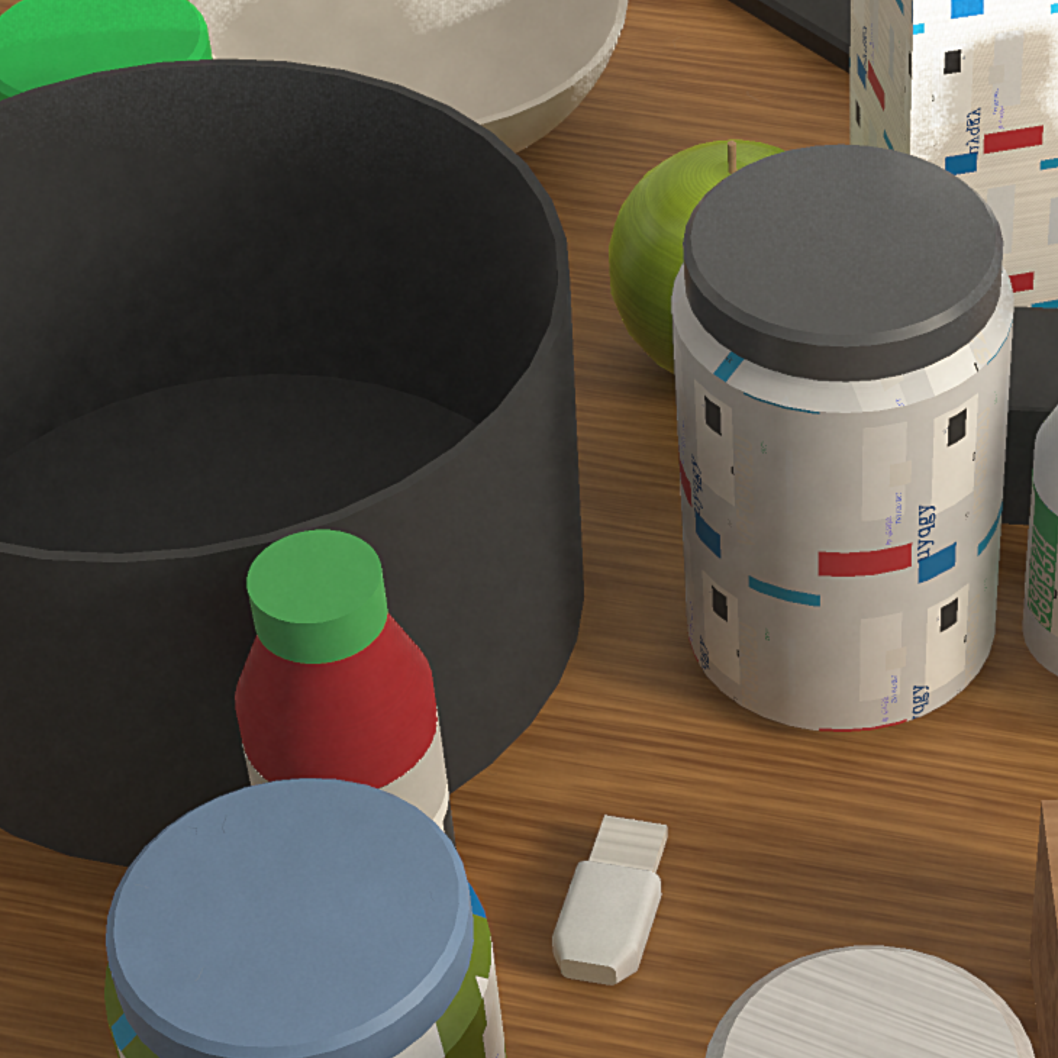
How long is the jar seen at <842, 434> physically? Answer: 6.1 in
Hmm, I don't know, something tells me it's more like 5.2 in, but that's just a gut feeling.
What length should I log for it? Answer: 6.1 in
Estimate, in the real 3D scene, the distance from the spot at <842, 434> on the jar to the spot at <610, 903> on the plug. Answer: 5.3 in
